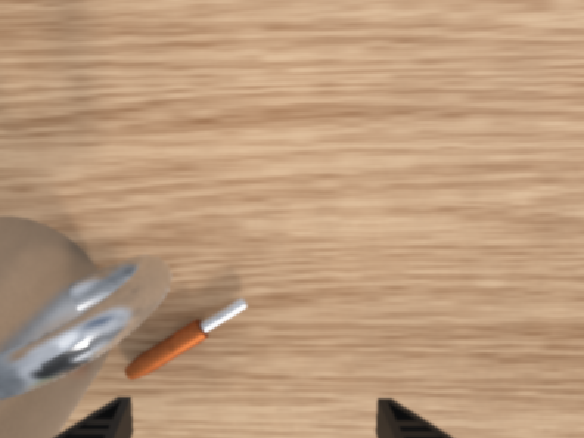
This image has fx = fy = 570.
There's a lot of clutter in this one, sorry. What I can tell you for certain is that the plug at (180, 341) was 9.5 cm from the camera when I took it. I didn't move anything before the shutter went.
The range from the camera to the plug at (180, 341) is 9.5 cm.
